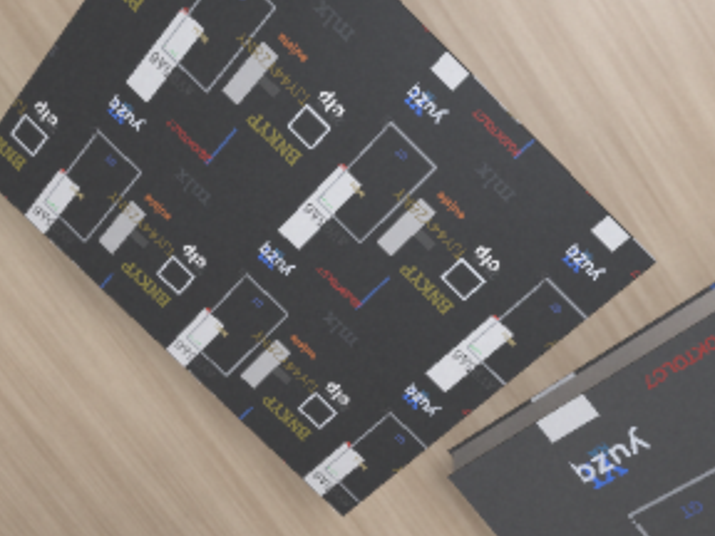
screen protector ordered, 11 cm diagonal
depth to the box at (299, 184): 27.4 cm
